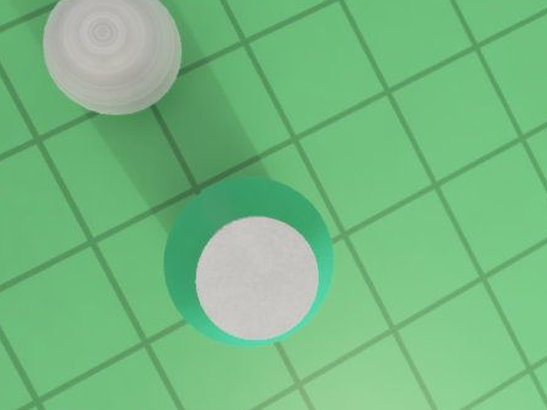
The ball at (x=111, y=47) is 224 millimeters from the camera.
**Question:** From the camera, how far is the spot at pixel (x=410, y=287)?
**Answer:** 280 millimeters

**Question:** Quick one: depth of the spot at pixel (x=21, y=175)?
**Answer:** 269 millimeters

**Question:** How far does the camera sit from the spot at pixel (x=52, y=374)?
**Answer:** 270 millimeters

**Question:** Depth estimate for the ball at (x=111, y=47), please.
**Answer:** 224 millimeters

